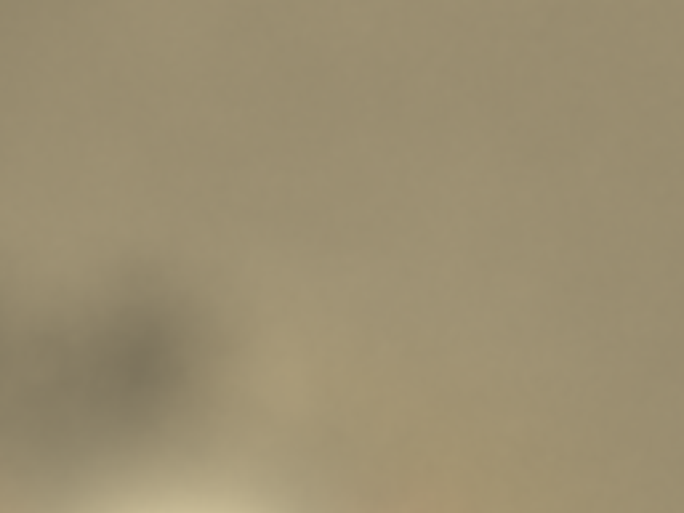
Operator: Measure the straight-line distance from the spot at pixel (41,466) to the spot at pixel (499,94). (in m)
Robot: 0.074
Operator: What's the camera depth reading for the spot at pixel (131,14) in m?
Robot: 0.16
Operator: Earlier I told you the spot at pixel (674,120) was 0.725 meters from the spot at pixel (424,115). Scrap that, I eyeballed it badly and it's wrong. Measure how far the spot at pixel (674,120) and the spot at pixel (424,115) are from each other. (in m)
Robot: 0.031
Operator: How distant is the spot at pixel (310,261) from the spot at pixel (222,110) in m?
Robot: 0.022
